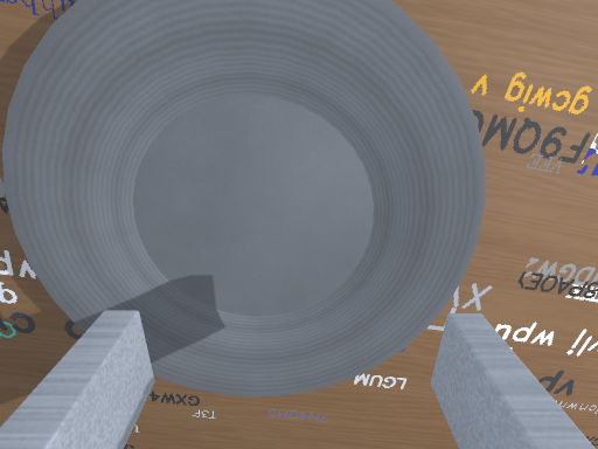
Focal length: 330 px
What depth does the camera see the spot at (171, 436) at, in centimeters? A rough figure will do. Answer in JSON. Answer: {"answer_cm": 19}
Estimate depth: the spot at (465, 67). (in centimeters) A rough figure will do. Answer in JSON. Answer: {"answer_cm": 11}
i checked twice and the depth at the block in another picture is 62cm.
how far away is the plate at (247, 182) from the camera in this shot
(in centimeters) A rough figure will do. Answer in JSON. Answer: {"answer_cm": 12}
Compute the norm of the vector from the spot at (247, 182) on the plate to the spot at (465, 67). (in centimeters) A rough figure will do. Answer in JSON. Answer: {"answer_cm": 9}
